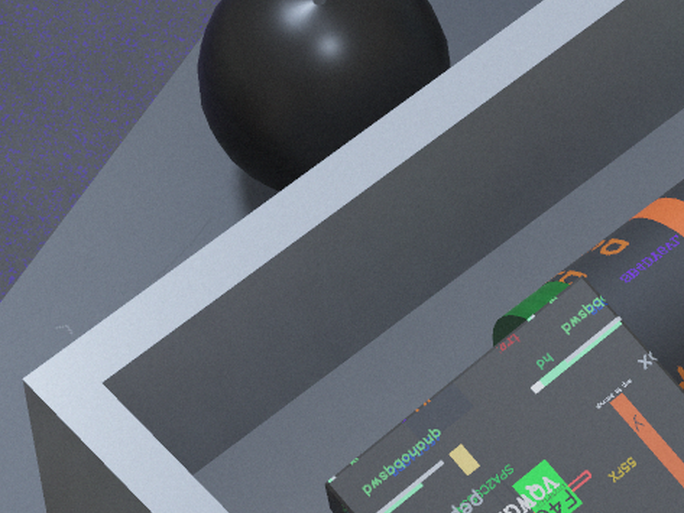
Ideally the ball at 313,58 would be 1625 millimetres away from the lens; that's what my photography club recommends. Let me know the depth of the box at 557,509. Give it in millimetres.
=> Roughly 1135 millimetres.
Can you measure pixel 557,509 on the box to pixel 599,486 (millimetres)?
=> Just about 11 millimetres.
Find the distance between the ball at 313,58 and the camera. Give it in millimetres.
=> I'd estimate 1228 millimetres.
